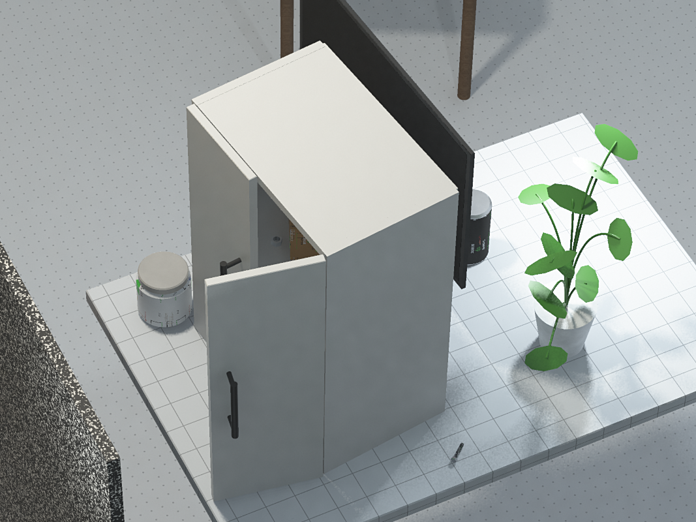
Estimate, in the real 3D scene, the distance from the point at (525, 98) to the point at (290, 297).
2.2 m

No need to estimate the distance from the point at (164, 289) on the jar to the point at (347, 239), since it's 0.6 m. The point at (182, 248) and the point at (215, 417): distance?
1.76 m

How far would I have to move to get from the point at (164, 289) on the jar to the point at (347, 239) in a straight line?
0.6 m

